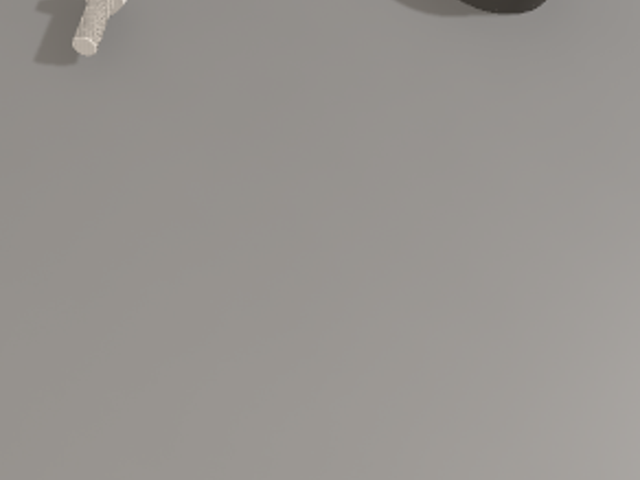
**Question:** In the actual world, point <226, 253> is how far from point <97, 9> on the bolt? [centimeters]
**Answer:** 9.1 cm

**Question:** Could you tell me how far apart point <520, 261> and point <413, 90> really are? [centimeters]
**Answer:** 7.1 cm

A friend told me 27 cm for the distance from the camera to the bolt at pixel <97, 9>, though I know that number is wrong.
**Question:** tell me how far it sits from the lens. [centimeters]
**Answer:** 29.5 cm

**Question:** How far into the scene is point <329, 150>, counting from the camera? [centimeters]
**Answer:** 30.1 cm

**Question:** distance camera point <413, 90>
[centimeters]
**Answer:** 32.3 cm

